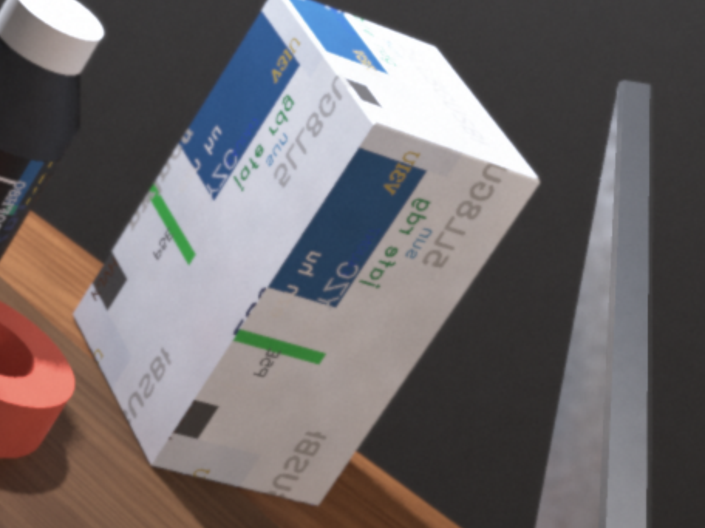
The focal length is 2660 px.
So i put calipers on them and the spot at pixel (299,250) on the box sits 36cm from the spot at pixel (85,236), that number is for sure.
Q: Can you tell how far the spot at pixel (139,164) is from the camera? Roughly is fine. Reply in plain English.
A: The depth is 101cm.
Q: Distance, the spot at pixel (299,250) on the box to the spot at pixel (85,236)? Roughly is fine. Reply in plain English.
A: The stated value is 36cm.
